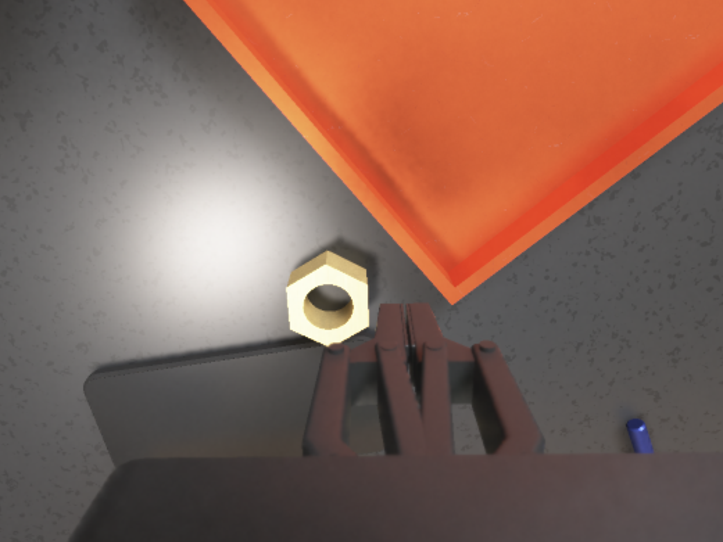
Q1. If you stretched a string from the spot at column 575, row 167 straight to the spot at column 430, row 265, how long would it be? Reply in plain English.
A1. Approximately 8.4 cm.

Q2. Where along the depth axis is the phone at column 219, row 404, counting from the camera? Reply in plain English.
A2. Roughly 28.4 cm from the viewpoint.

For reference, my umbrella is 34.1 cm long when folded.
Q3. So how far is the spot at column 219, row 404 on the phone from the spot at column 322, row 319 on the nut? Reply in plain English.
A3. Estimated: 7.8 cm.

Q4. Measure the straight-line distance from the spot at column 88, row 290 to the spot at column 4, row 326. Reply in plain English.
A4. About 5 cm.

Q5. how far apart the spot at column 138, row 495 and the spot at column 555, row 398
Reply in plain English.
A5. Estimated: 26.6 cm.

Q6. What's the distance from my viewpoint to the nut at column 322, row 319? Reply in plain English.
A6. Maybe 26.4 cm.

